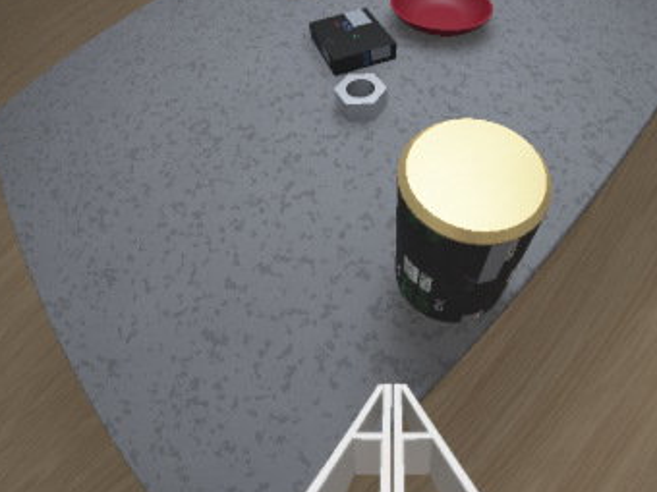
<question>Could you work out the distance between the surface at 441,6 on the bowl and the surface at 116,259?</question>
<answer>413 mm.</answer>
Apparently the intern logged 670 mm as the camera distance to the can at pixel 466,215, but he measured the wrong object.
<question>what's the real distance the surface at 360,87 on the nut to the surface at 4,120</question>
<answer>446 mm.</answer>
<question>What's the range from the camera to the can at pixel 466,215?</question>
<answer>184 mm.</answer>
